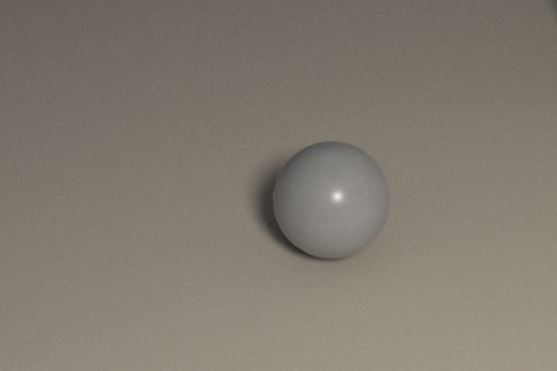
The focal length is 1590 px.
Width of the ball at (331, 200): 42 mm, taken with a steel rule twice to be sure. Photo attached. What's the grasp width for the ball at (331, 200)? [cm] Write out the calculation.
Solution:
Physical size = 4.2 cm, as given
Answer: 4.2 cm
